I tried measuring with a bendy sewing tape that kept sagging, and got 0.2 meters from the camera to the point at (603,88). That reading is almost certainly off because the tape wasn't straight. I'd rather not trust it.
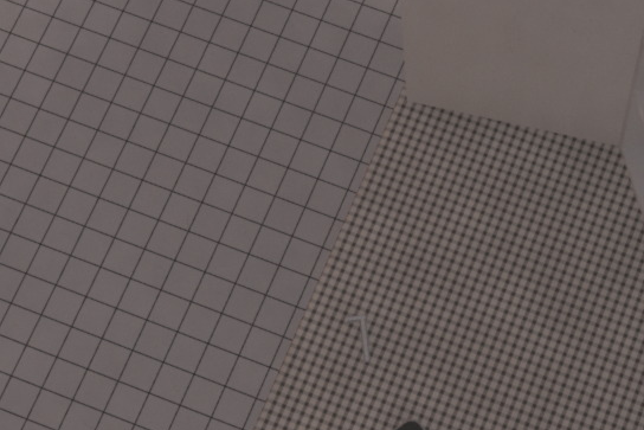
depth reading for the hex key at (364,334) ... 1.7 meters.
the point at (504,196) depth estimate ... 1.7 meters.
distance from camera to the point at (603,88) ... 1.6 meters.
